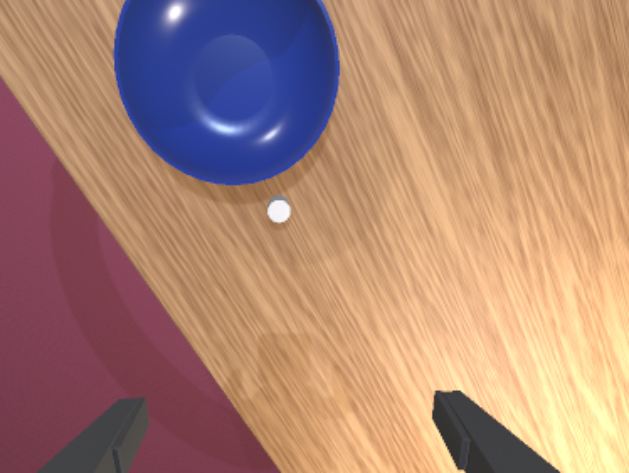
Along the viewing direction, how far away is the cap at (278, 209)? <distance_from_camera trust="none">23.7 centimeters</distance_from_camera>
Roughly 34.1 centimeters.
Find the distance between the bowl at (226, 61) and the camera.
About 33 centimeters.
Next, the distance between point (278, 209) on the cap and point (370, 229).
Straight line: 9.3 centimeters.
